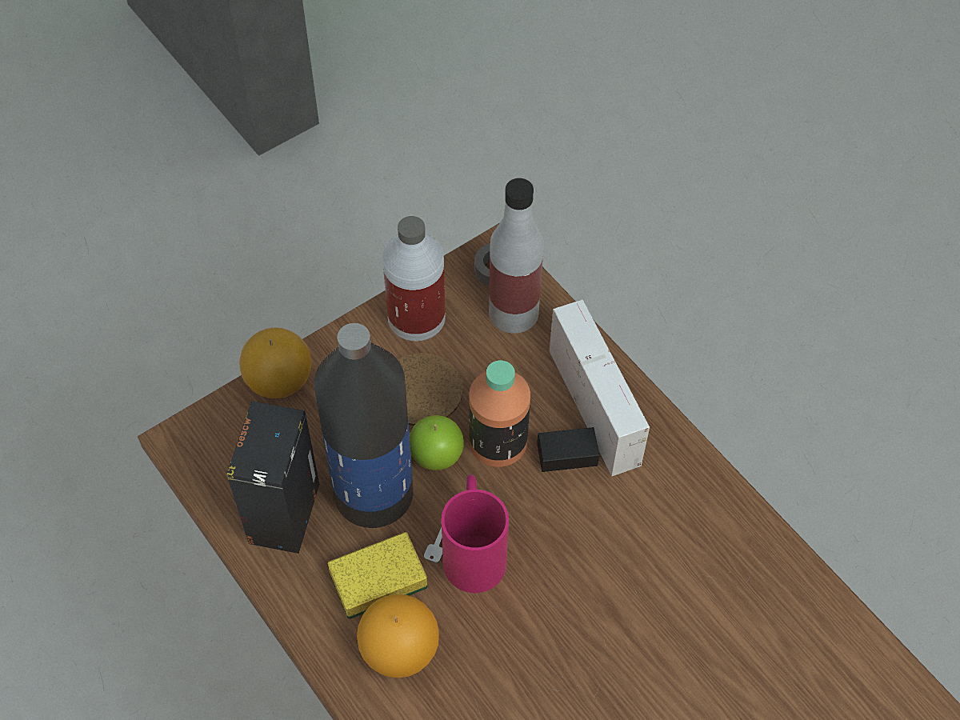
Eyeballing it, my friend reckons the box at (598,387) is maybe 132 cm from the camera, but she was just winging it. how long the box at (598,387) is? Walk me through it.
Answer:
Depth ≈ 154.5 cm
Endpoints: (558, 307), (638, 467)
Span in the image = √((638 − 558)² + (467 − 307)²) = 179 px
Focal length ≈ 1380 px
Physical span = depth × span in the image ÷ focal length = 154.5 × 179 ÷ 1380 = 20.0 cm
